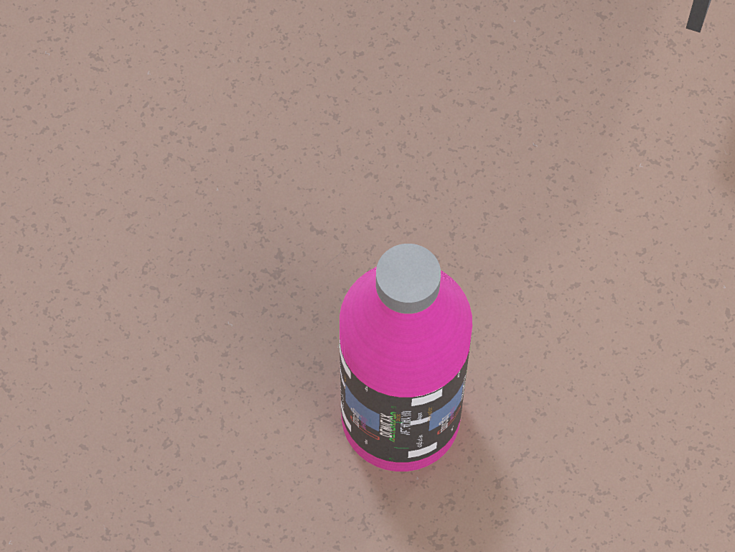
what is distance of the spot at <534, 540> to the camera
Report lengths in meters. It's about 1.081 metres away.
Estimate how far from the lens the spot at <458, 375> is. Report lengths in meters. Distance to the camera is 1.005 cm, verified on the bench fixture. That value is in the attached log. That 1.005 cm doesn't fit this picture. I'd estimate 1.005 metres.
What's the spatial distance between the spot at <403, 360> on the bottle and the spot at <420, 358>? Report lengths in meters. Straight line: 0.008 metres.
